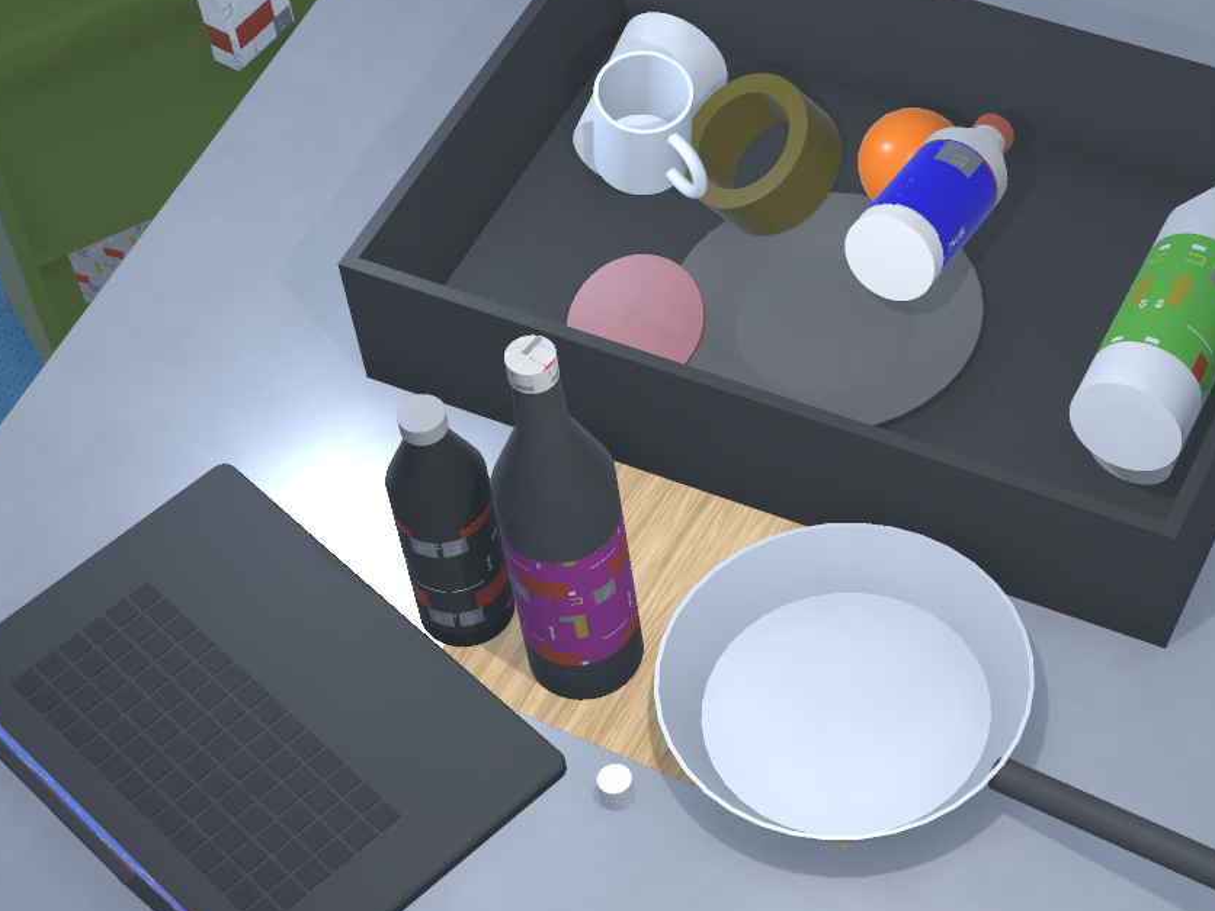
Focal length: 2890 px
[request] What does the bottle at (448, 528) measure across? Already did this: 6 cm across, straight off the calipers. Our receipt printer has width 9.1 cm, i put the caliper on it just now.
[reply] 6 cm.
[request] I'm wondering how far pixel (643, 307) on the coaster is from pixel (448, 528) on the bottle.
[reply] ~28 cm.
